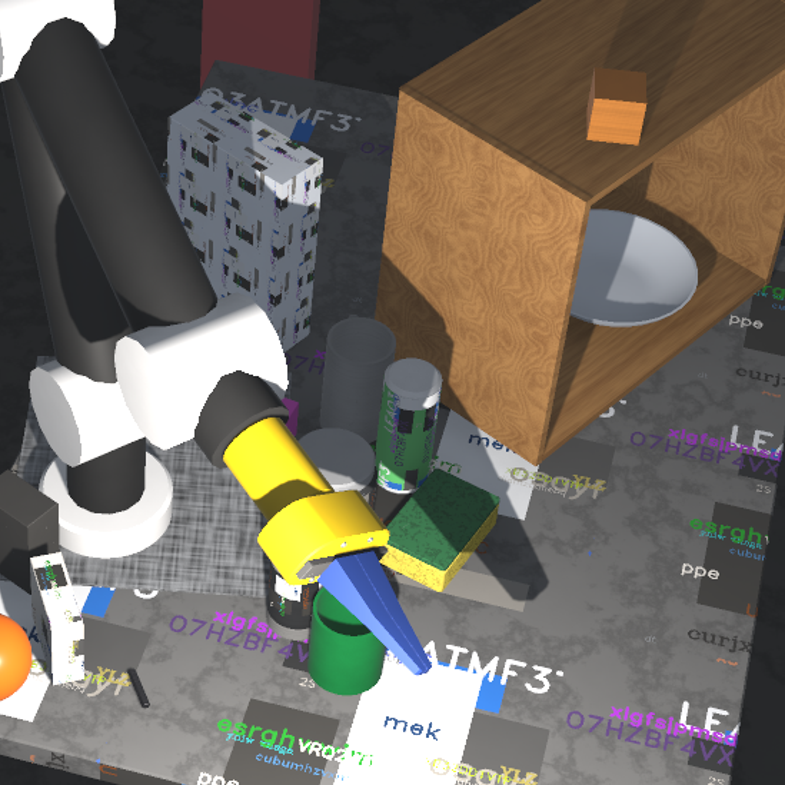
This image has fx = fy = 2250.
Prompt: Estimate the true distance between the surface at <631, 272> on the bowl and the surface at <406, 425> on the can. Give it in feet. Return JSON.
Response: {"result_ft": 1.4}

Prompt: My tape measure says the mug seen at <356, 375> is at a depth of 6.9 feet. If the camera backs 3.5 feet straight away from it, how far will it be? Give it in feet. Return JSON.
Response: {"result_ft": 10.4}

